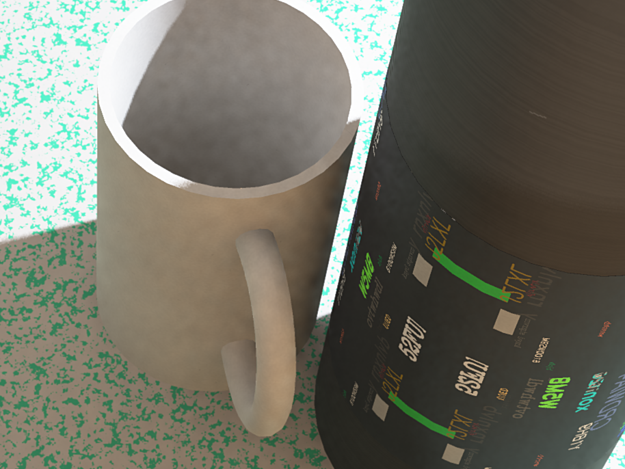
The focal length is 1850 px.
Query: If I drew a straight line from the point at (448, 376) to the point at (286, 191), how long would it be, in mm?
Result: 60mm
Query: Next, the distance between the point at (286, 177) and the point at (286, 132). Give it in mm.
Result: 21mm
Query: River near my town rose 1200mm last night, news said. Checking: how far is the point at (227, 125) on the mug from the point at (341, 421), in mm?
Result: 93mm
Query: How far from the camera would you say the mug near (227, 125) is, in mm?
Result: 535mm
